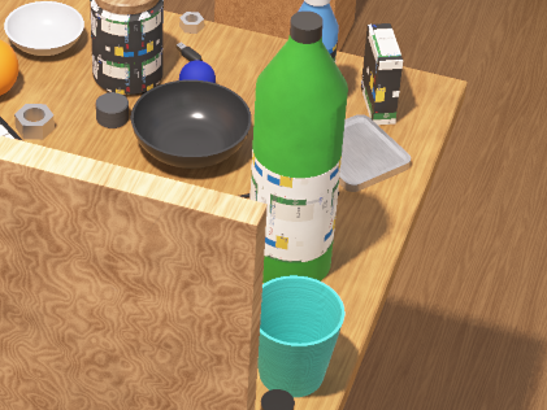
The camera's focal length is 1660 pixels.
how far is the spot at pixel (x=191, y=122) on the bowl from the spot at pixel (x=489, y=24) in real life 1.601 metres
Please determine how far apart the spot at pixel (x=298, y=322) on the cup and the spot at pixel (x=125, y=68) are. 0.428 metres
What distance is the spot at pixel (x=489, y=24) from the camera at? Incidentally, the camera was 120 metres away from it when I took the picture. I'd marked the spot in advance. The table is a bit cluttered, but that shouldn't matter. That 120 metres doesn't fit this picture. I'd estimate 3.372 metres.
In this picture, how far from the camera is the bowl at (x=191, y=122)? 1.886 metres
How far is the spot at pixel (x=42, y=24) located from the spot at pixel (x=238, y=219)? 1.086 metres
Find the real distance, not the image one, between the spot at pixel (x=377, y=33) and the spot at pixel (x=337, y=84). 0.336 metres
